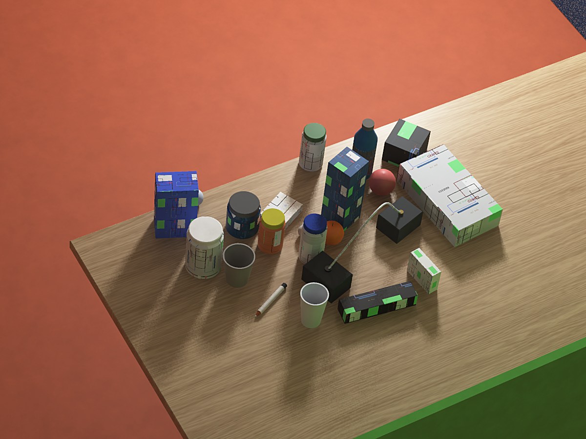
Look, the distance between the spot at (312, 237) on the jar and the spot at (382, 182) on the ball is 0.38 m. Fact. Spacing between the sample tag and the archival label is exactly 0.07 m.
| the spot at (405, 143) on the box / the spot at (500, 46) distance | 1.77 m |
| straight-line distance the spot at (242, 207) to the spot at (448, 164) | 0.71 m |
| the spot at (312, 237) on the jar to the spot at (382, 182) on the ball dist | 0.38 m |
